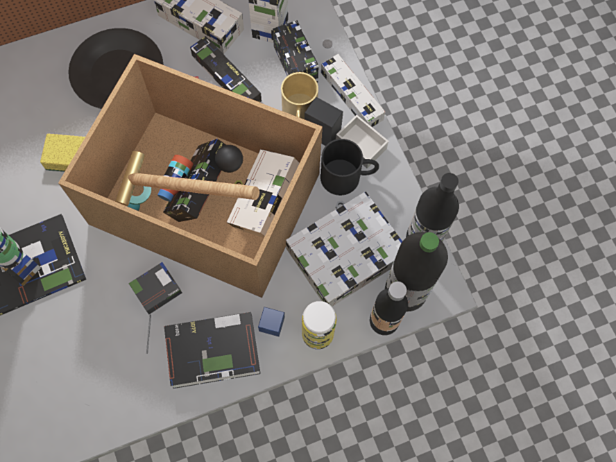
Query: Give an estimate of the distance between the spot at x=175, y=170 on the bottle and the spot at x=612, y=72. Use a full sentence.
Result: The distance from the spot at x=175, y=170 on the bottle to the spot at x=612, y=72 is 1.81 meters.
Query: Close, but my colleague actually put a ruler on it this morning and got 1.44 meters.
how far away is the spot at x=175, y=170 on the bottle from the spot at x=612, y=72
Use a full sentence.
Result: The vector from the spot at x=175, y=170 on the bottle to the spot at x=612, y=72 has a length of 1.44 meters.
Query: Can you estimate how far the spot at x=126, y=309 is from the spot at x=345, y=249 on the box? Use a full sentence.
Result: Taking depth into account, the spot at x=345, y=249 on the box and the spot at x=126, y=309 are 0.36 meters apart.
